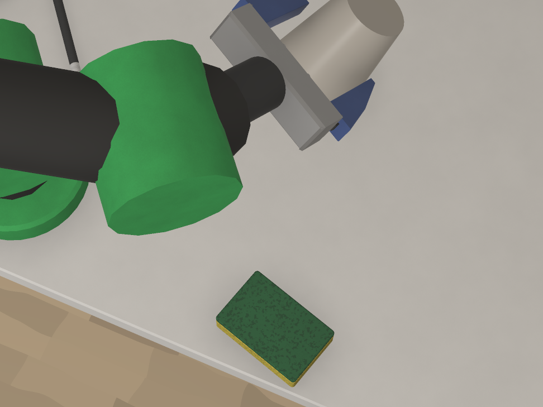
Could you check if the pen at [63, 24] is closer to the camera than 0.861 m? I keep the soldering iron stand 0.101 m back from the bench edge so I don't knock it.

nope

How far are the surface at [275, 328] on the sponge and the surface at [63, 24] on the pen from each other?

around 0.377 m

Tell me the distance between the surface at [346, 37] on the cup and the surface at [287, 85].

around 0.093 m

